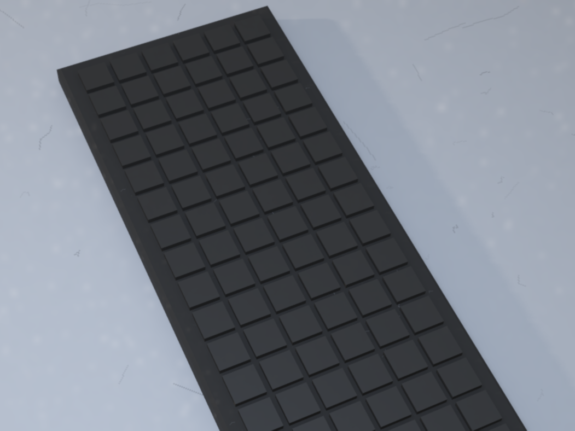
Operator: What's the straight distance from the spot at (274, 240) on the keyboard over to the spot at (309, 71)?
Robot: 131 mm
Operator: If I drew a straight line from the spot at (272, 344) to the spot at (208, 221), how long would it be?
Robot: 79 mm
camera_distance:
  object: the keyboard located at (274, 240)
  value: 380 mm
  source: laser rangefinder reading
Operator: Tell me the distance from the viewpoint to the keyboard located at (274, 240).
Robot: 380 mm
